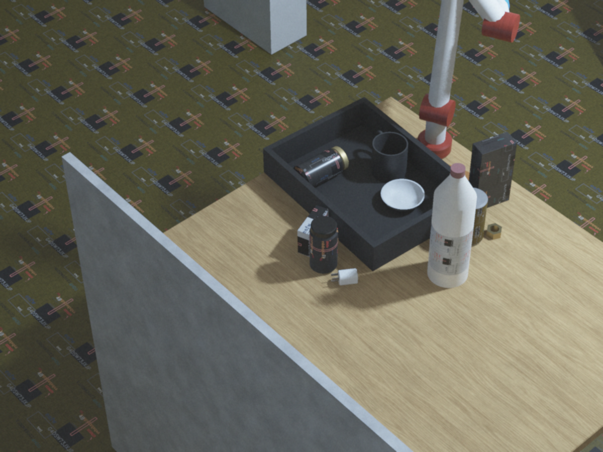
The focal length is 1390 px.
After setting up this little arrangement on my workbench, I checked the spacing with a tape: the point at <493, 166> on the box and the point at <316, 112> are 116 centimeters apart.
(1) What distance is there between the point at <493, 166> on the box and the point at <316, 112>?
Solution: 116 centimeters
